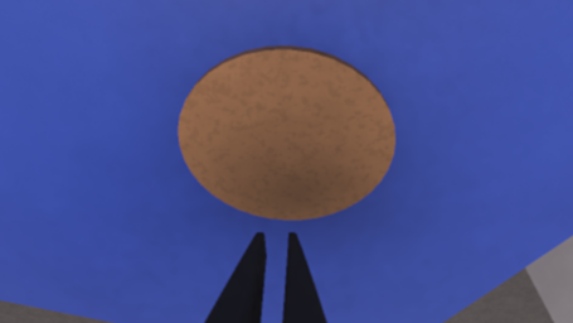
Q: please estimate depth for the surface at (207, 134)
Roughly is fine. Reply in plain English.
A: Around 16 cm.
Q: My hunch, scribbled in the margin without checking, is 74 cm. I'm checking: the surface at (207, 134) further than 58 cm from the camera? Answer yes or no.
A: no
